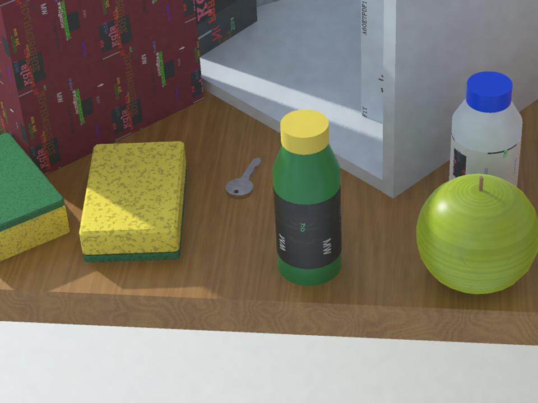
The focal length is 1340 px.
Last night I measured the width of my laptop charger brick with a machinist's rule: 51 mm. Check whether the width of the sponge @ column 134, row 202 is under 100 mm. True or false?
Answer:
true
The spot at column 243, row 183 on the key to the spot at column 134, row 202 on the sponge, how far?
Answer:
89 mm
